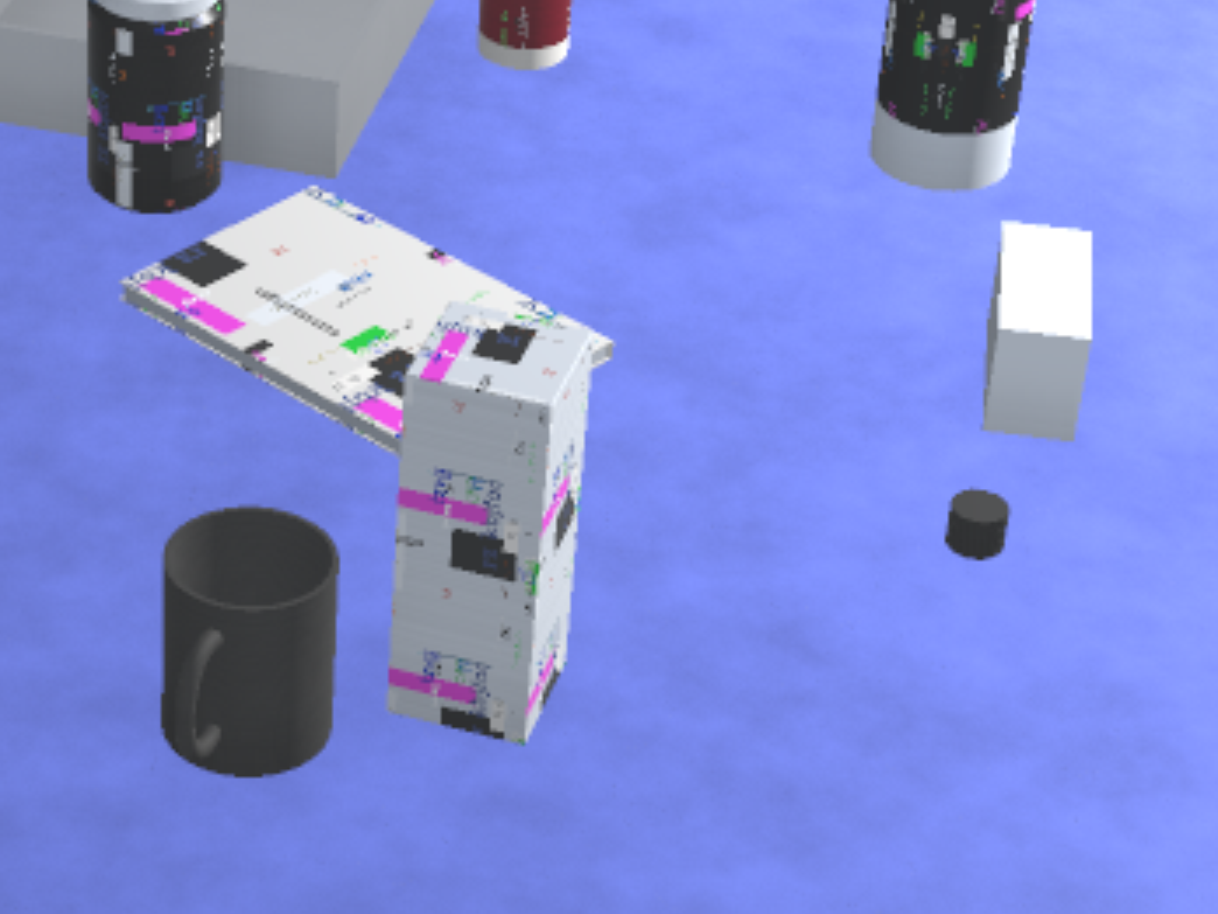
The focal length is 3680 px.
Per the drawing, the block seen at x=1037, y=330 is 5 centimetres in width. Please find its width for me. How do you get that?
Actual span = 5.0 cm (from the question)
Answer: 5.0 cm
